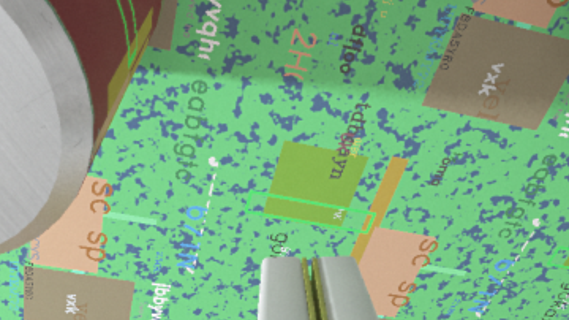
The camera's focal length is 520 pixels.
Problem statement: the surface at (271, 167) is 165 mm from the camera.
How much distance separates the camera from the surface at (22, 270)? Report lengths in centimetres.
About 17.6 cm.
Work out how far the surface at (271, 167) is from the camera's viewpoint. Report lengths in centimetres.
16.5 cm.
